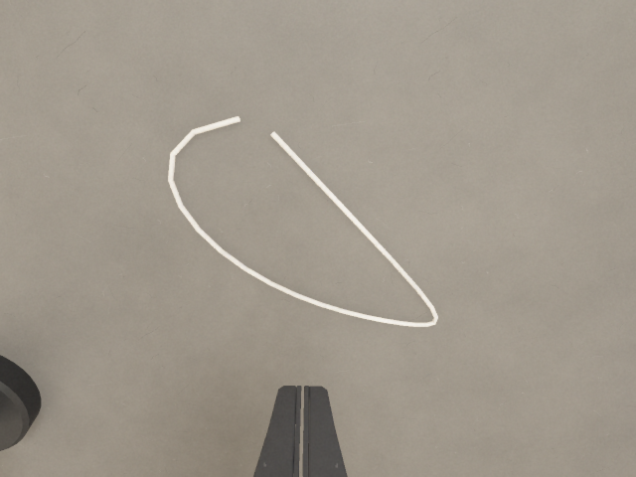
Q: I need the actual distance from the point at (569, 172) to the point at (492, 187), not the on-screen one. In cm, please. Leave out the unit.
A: 4.5
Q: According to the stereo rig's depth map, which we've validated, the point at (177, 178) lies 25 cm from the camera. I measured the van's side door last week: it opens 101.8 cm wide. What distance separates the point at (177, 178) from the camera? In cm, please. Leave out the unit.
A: 25
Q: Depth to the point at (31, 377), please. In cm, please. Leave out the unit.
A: 31.5
